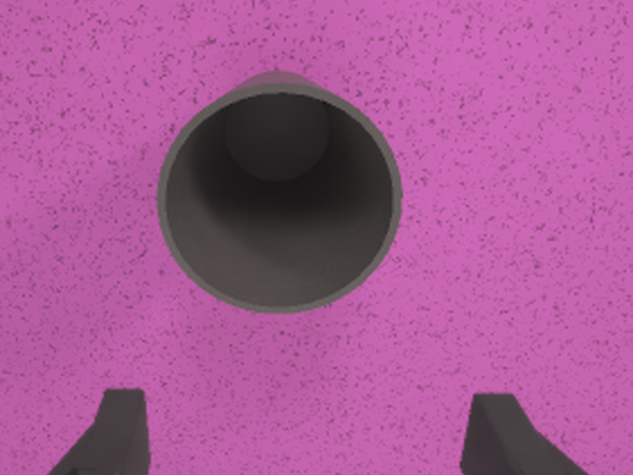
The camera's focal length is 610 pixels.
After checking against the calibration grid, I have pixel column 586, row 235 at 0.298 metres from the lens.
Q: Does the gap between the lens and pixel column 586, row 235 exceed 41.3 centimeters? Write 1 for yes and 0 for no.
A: 0
